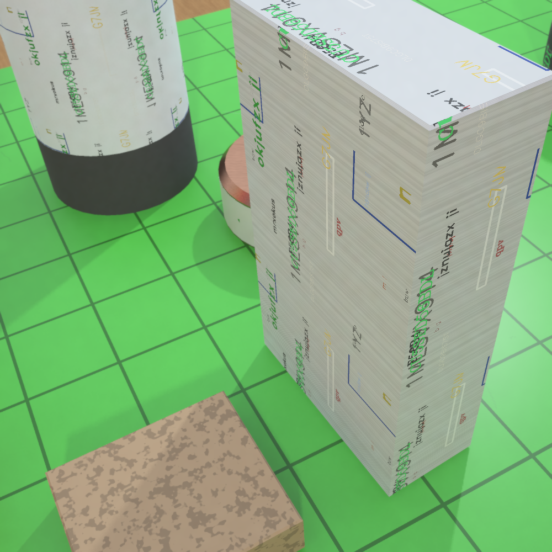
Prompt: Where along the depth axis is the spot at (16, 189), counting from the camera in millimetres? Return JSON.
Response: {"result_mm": 421}

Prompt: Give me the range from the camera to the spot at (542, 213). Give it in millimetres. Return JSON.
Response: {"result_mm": 378}

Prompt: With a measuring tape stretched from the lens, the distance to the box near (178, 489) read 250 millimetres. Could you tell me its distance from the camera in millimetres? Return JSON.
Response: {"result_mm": 250}

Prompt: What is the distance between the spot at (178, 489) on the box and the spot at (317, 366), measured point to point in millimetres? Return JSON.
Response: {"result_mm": 70}

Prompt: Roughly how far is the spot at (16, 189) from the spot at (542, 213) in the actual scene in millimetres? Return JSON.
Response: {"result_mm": 302}

